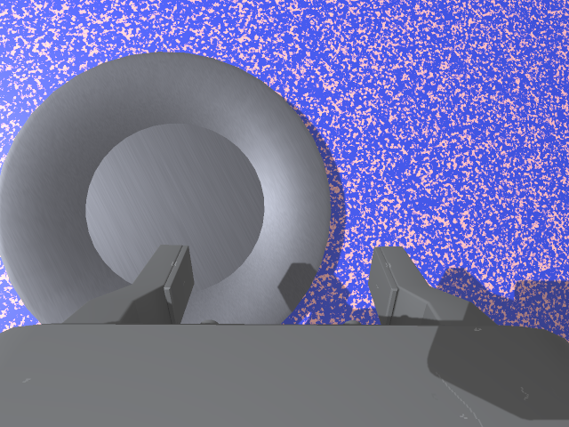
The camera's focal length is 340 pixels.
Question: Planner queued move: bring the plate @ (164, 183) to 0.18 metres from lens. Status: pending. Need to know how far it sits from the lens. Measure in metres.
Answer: 0.208 metres.

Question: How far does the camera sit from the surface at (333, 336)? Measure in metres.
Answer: 0.071 metres.

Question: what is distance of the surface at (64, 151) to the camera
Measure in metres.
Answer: 0.194 metres.

